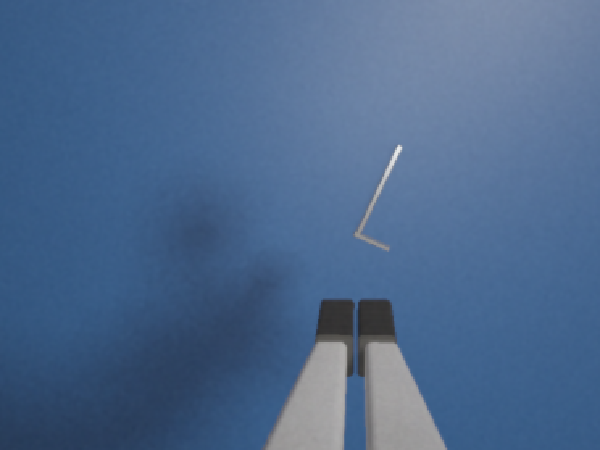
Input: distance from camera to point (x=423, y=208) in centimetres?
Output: The distance between the lens and point (x=423, y=208) is 28 cm.
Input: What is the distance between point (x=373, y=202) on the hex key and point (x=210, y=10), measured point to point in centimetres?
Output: The distance from point (x=373, y=202) on the hex key to point (x=210, y=10) is 15 cm.
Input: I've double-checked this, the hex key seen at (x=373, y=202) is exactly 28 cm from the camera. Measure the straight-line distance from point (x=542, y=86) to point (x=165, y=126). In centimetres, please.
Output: As the crow flies, point (x=542, y=86) to point (x=165, y=126) is 23 cm.
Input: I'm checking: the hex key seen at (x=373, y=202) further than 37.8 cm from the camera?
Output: no
